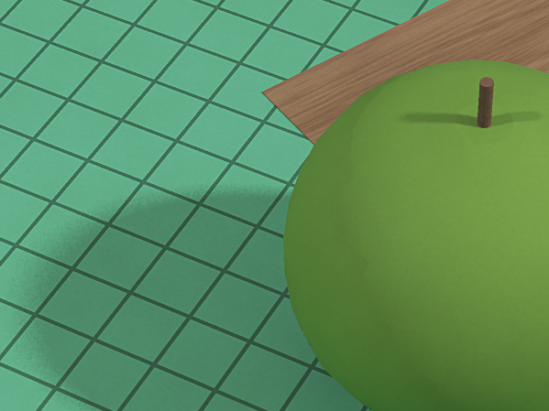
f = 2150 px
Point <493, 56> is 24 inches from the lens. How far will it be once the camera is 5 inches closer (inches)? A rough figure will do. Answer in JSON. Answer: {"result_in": 19}
